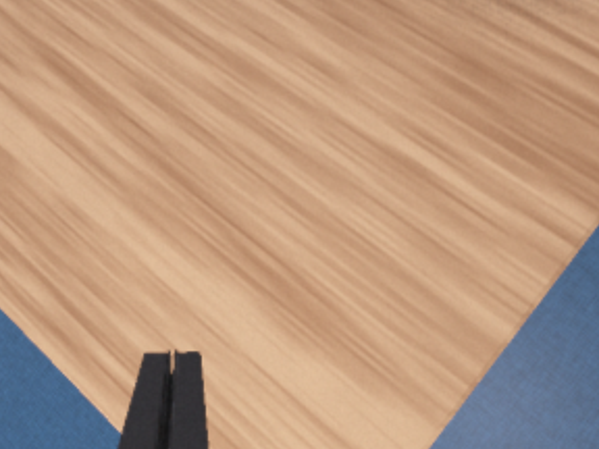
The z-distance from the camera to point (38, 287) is 33.2cm.
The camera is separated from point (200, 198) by 31.1cm.
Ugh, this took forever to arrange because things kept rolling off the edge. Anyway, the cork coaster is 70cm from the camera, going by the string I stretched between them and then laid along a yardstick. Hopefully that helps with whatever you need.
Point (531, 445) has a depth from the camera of 115.1cm.
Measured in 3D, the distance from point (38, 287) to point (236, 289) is 10cm.
